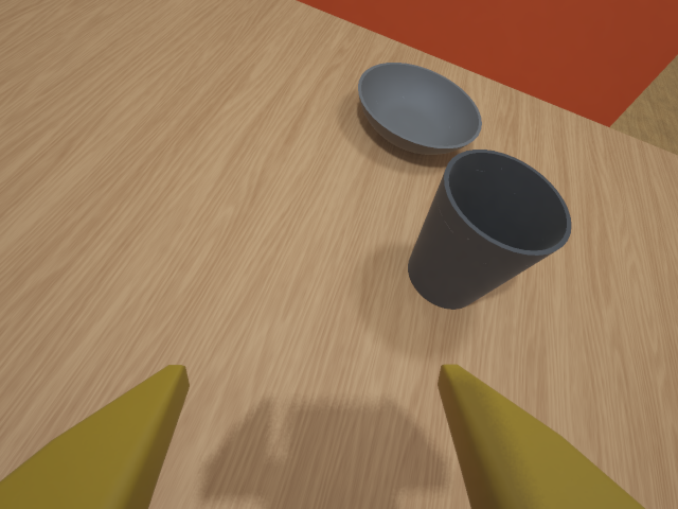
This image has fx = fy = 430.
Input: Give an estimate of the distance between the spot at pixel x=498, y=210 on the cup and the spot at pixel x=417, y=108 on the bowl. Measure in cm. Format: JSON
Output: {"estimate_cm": 17.9}
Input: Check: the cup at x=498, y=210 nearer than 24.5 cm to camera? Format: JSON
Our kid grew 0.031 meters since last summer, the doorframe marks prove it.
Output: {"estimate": false}
